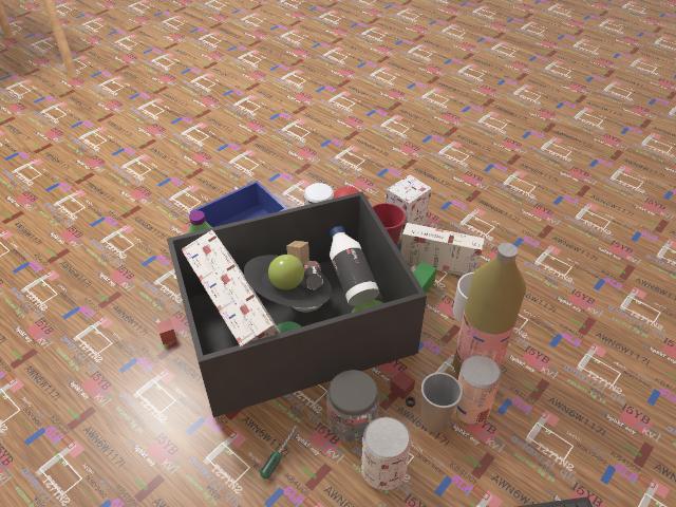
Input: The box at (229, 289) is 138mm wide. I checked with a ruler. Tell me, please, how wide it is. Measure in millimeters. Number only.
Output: 138
